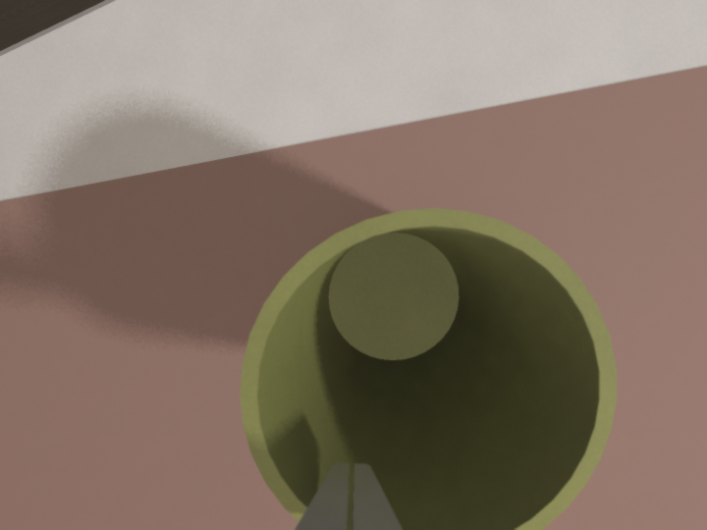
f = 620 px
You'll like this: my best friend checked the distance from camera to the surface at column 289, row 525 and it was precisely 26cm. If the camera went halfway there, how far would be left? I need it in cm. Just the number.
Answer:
13
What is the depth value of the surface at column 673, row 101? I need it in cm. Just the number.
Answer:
23.4
